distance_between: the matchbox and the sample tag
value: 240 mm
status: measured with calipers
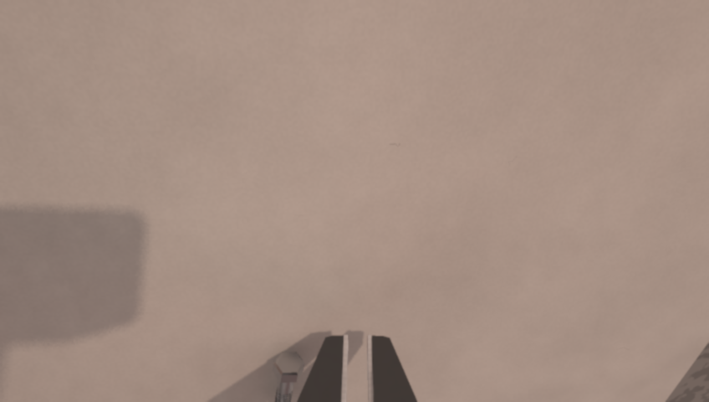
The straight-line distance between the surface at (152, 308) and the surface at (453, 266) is 80 mm.
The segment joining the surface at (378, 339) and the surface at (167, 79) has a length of 80 mm.
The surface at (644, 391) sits 169 mm from the camera.
